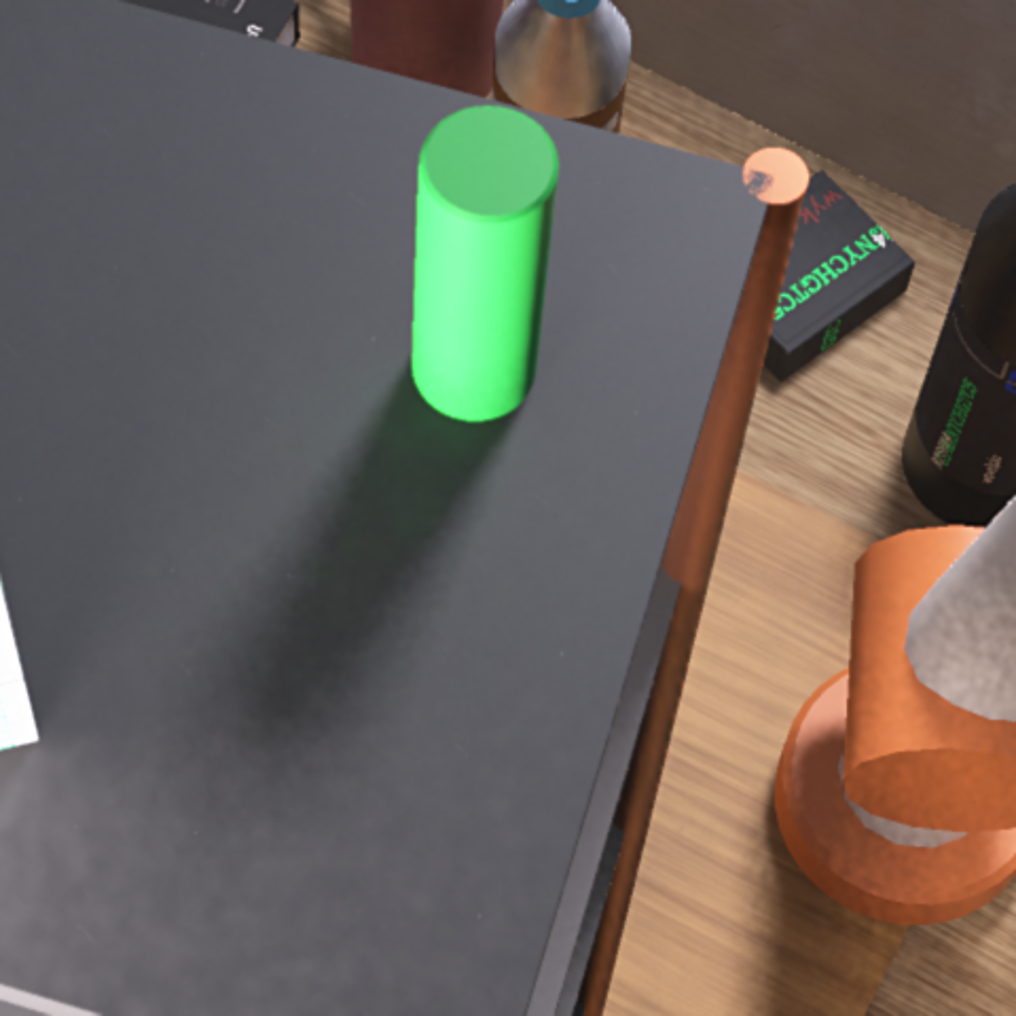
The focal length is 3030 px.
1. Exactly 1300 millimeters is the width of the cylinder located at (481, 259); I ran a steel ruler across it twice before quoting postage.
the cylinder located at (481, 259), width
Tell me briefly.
About 23 millimeters, going by the photo. Is 1300 millimeters a typo?
